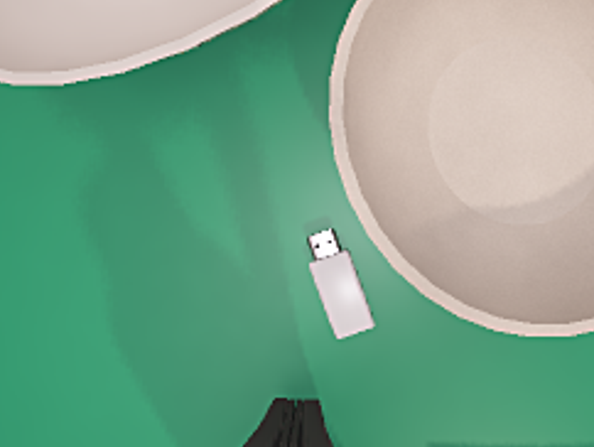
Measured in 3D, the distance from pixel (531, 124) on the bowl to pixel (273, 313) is 0.09 m.
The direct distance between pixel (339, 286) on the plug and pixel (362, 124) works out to 0.05 m.
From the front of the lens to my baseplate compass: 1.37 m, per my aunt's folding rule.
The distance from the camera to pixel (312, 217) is 0.15 m.
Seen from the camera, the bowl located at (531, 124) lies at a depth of 0.13 m.
